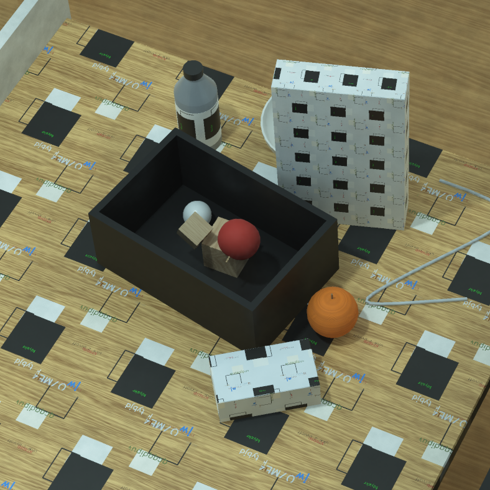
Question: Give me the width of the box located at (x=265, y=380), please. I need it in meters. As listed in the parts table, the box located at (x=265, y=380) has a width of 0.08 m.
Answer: 0.08

